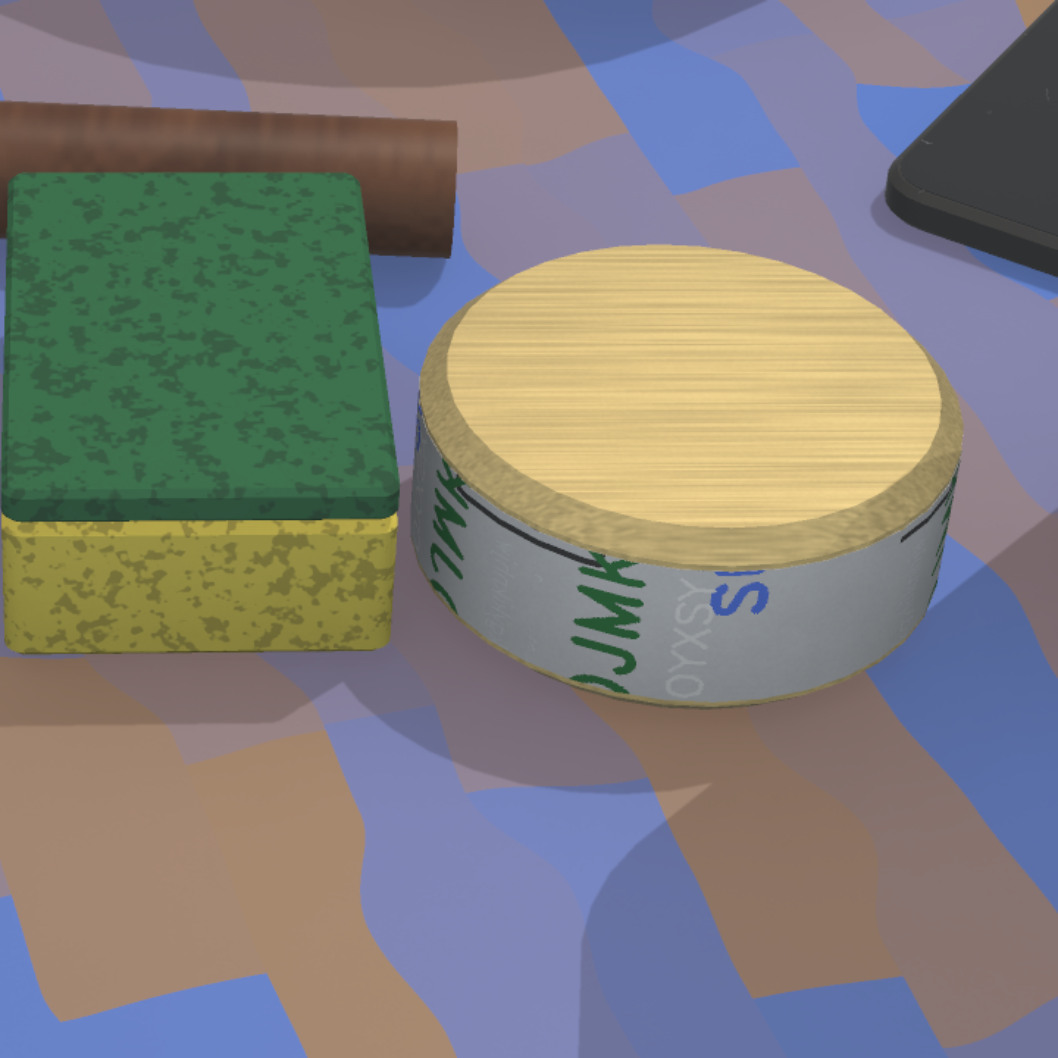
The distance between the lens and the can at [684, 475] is 50 centimetres.
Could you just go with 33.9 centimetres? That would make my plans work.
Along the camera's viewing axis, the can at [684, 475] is 50 centimetres out.
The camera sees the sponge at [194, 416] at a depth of 51.1 centimetres.
